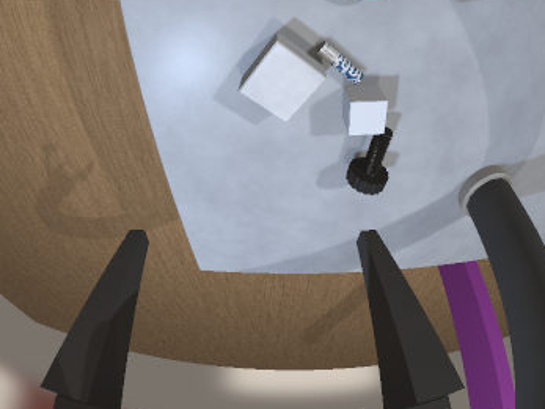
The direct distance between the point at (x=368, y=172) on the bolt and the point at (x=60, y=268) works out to 103.8 inches.
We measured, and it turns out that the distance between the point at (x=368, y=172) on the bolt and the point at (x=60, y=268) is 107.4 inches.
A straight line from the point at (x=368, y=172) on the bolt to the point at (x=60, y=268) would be 107.4 inches long.
